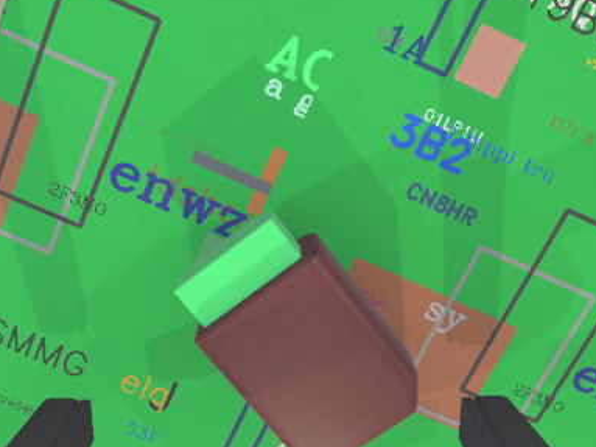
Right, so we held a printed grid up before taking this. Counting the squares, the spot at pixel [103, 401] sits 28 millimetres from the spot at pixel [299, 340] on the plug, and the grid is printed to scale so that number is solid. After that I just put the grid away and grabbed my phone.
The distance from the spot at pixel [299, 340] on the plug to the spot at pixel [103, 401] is 28 millimetres.
